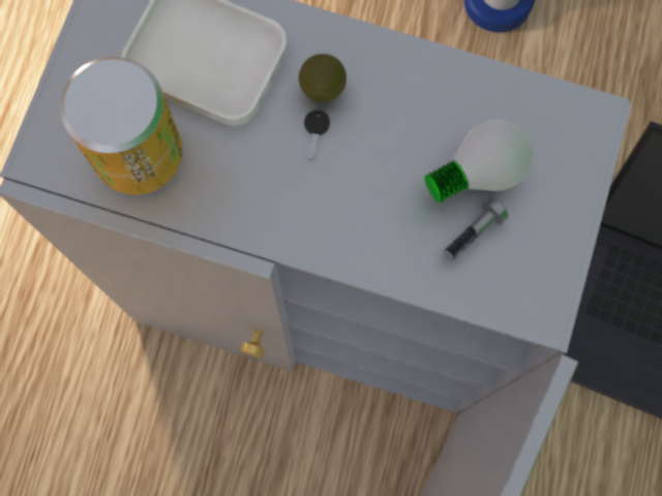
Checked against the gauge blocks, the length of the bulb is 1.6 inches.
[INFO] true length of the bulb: 1.6 inches
